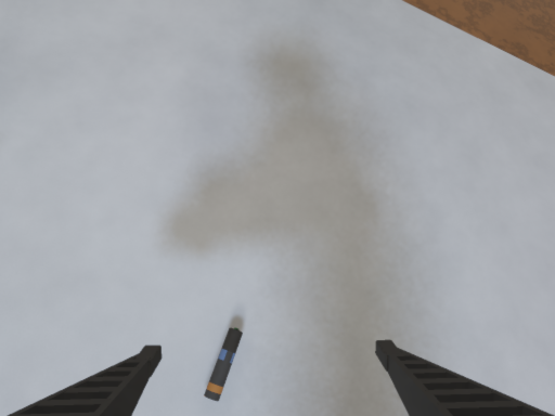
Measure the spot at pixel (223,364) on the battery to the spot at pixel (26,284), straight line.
0.145 meters

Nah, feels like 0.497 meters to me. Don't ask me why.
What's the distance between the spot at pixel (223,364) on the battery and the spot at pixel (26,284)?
0.145 meters

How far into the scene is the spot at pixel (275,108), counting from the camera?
0.328 meters

